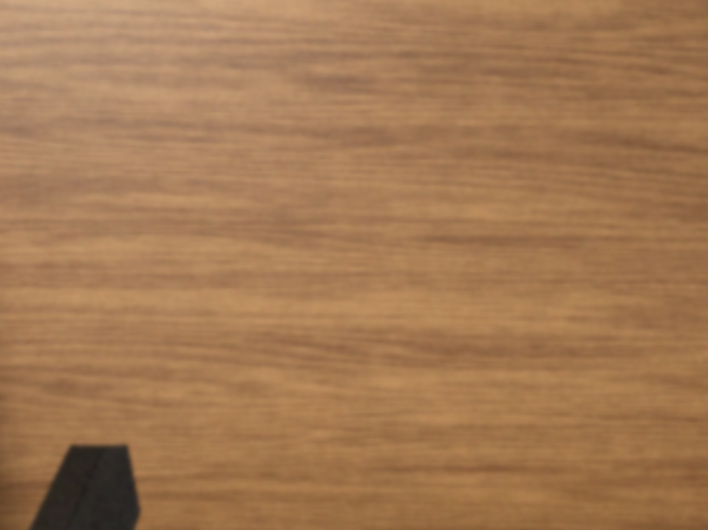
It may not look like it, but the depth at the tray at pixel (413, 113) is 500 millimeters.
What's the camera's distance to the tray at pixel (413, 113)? 500 millimeters.
